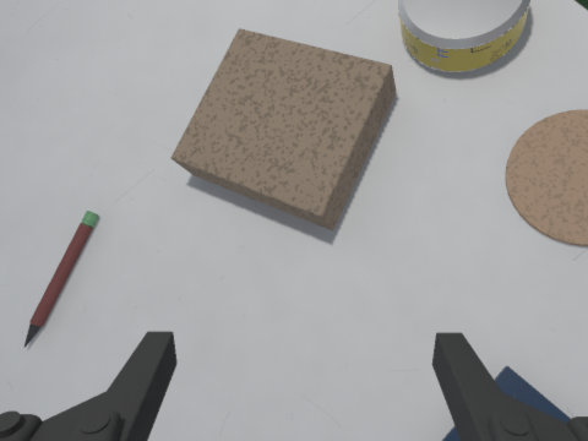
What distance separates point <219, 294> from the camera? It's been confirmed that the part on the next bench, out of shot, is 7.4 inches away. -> 13.1 inches
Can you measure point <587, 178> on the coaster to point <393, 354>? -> 6.3 inches
